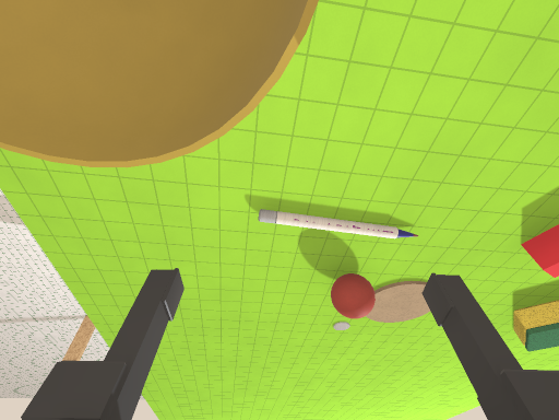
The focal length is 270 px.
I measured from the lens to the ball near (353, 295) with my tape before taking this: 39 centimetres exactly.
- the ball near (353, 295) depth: 39 centimetres
